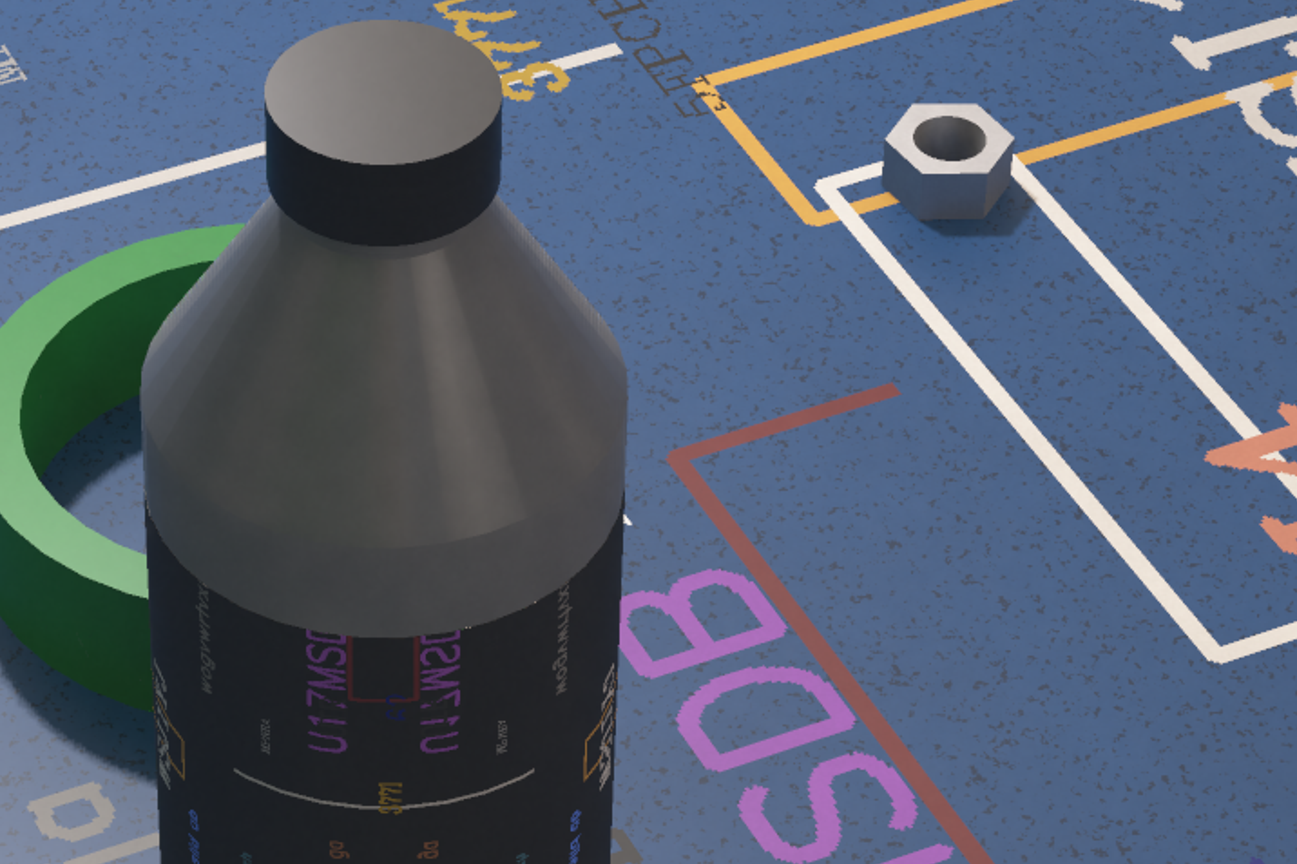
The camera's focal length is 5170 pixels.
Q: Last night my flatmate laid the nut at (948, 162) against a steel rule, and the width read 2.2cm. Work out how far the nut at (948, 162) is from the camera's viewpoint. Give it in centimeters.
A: Around 88.7cm.
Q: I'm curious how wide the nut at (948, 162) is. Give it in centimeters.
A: 2.2cm.
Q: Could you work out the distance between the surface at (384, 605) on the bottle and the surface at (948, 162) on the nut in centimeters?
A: Around 24.8cm.
